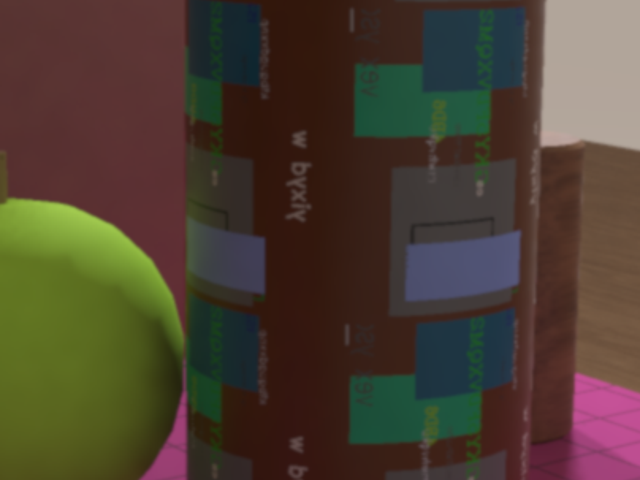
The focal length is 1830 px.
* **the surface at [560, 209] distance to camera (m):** 0.422
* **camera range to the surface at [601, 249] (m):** 4.726
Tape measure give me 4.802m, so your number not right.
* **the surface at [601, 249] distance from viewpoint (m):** 4.802
